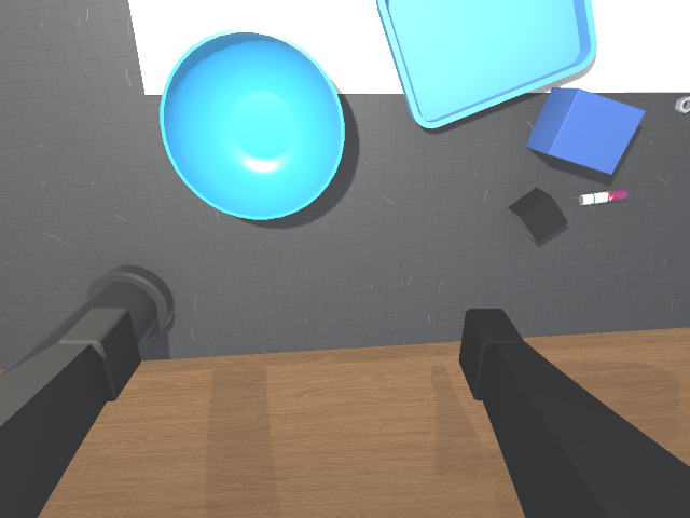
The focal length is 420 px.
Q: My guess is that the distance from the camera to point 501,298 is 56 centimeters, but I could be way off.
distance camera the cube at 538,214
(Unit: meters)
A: 0.412 m
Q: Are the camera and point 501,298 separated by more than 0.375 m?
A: yep
